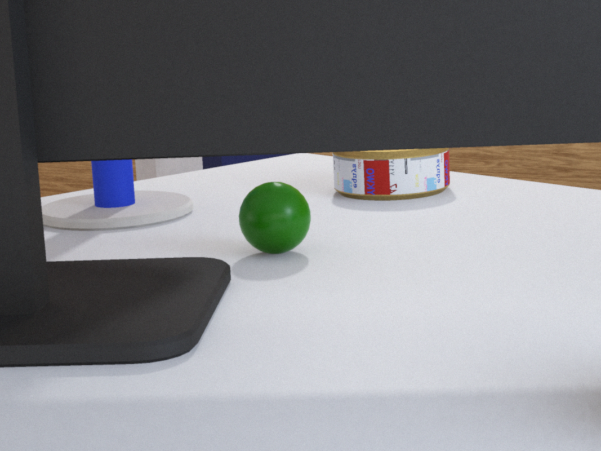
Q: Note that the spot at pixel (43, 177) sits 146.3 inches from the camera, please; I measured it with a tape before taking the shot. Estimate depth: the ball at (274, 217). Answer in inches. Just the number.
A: 24.2
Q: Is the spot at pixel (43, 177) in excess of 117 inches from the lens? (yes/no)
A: Yes
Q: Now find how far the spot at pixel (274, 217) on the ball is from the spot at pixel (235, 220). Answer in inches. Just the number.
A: 4.2
